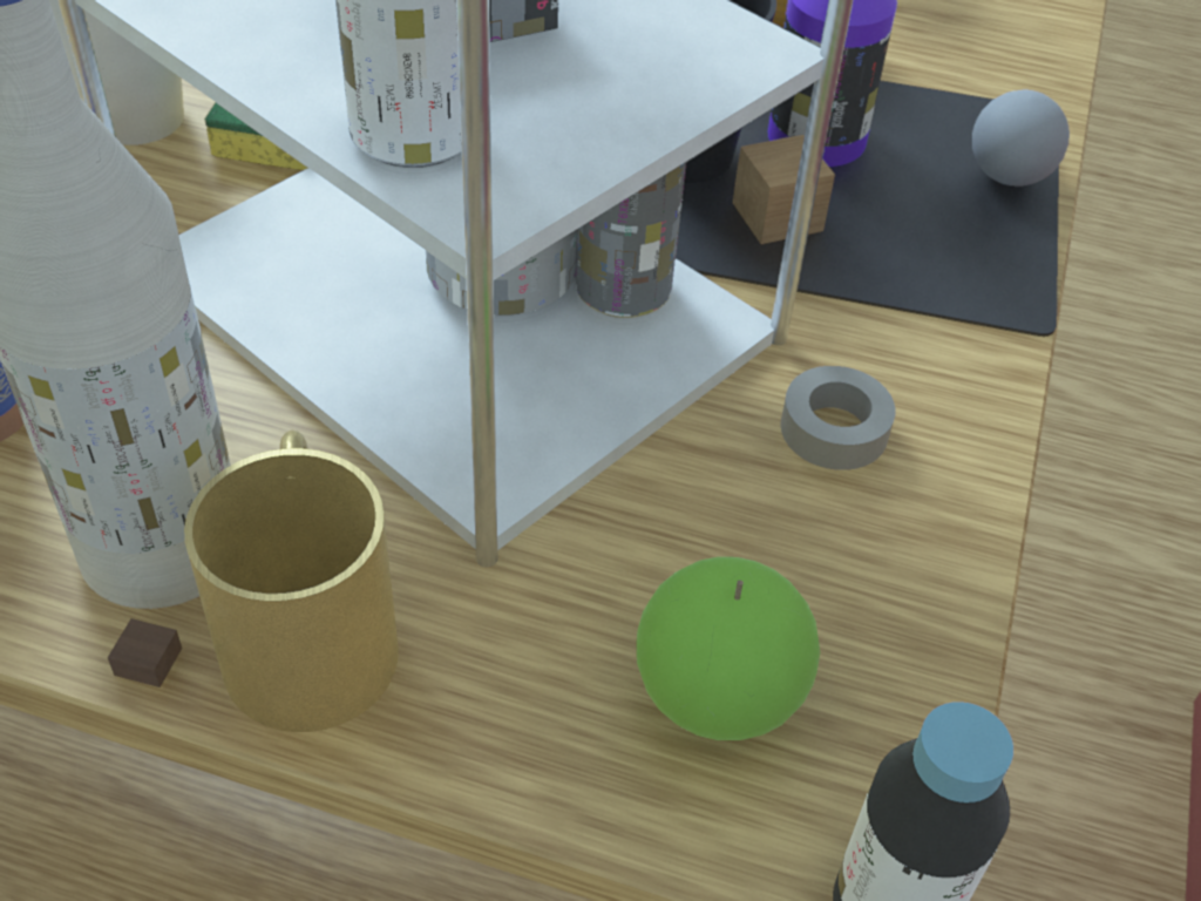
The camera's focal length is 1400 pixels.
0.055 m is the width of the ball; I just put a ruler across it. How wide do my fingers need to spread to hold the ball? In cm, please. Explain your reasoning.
True span = 5.5 cm, as given
Answer: 5.5 cm
